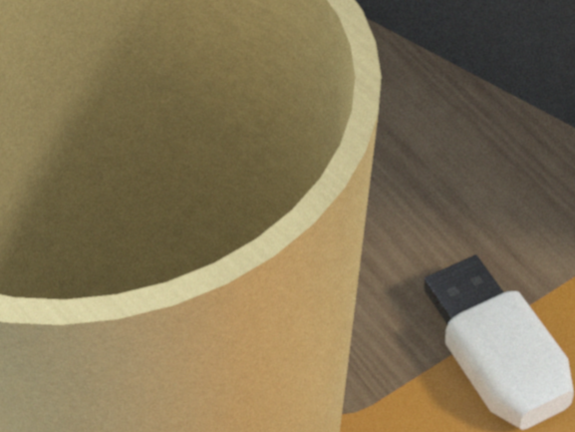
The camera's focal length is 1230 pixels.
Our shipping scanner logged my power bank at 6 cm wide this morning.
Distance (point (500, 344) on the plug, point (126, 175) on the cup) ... 7.7 cm
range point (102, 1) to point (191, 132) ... 2.7 cm
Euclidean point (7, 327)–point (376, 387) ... 11.8 cm
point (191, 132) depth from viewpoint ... 18.9 cm
